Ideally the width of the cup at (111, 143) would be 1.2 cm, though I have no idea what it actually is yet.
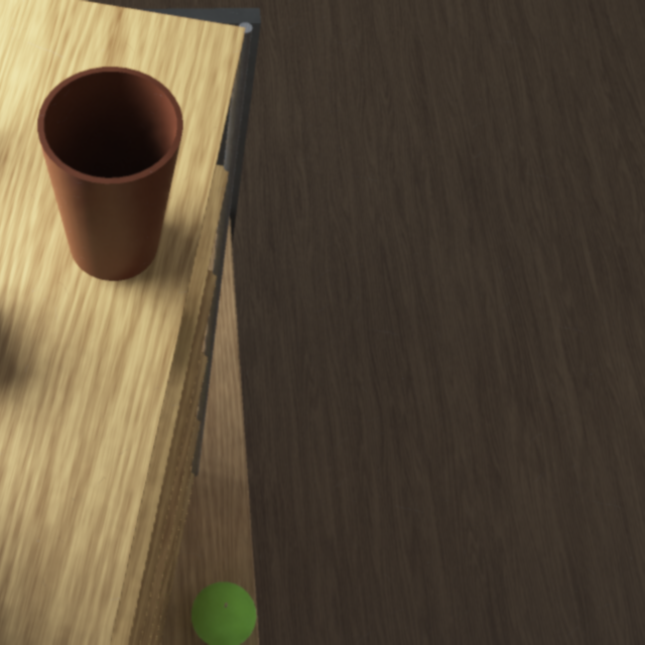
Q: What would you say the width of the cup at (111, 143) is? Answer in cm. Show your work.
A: Depth ≈ 57.5 cm
Edges: (53, 189), (178, 154)
Size in the image = √((178 - 53)² + (189 - 154)²) = 130 px
Focal length ≈ 1240 px
True size = depth · size in the image / focal length = 57.5 · 130 / 1240 = 6.0 cm
